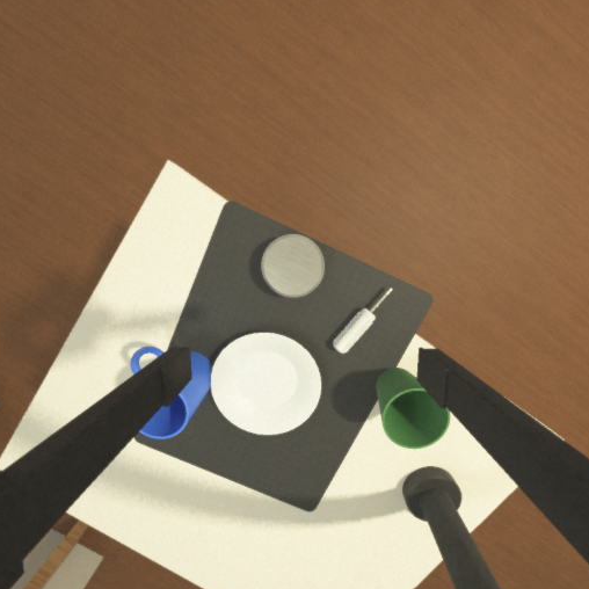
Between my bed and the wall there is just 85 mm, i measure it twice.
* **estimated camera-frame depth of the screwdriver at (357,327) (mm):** 401
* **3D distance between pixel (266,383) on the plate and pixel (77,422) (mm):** 382
